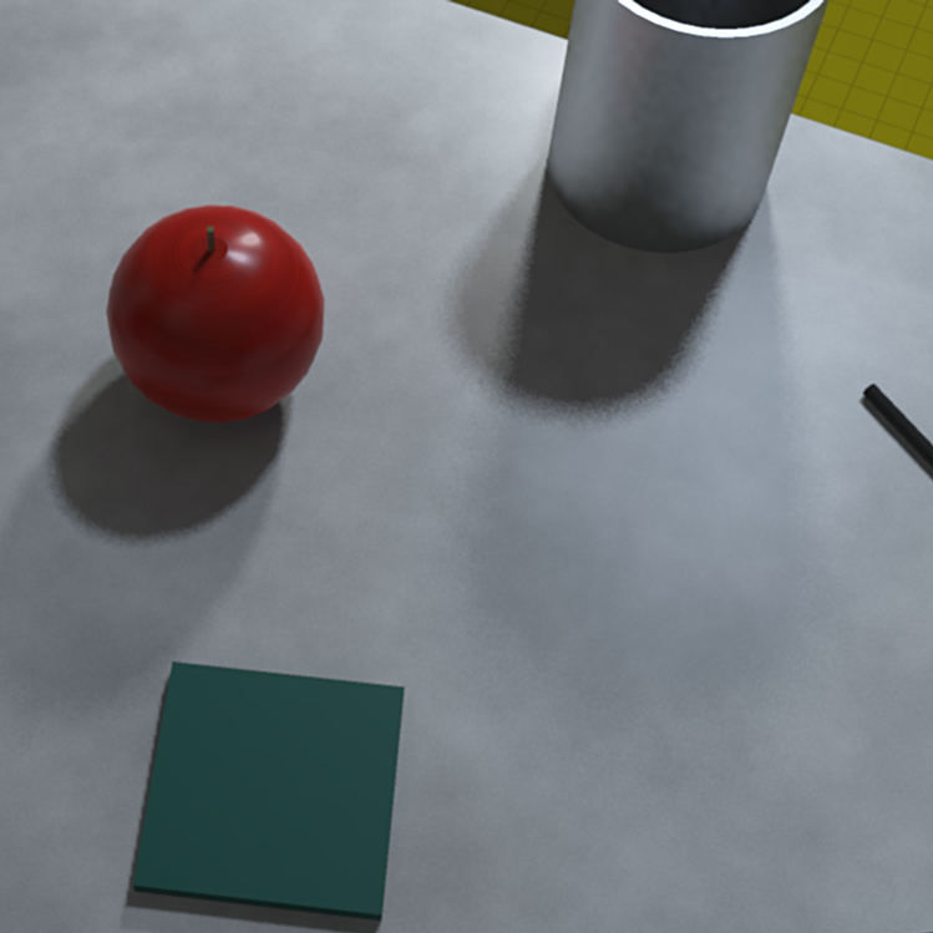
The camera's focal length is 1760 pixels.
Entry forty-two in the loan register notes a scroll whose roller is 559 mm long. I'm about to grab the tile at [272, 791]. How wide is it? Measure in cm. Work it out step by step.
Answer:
Depth: about 53.9 cm
Edges: (152, 777), (393, 803)
Span in the image = sqrt((393 - 152)^2 + (803 - 777)^2) = 242 px
True span = depth * span in the image / focal length = 53.9 * 242 / 1760 = 7.4 cm
